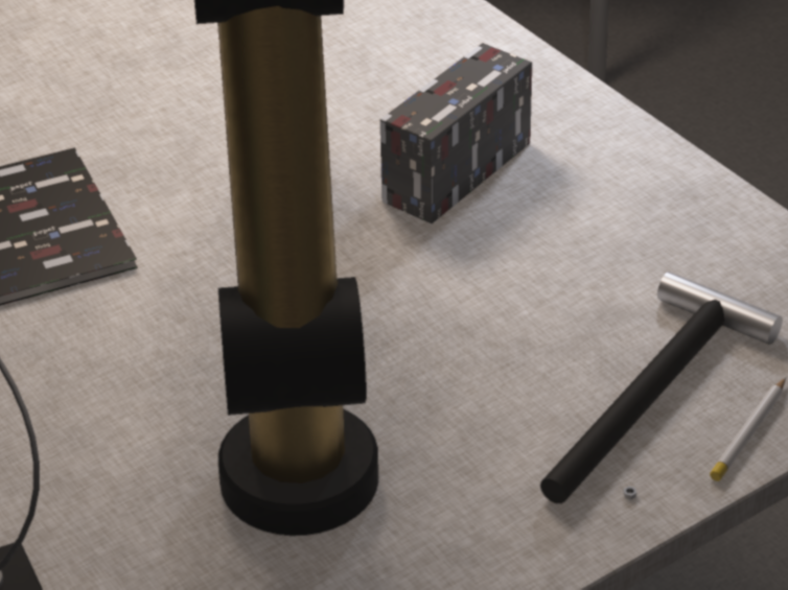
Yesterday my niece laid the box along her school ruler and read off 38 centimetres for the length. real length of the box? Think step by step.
Real size ≈ 38.0 cm (given)
There's nothing to calculate: the length is 38.0 cm.
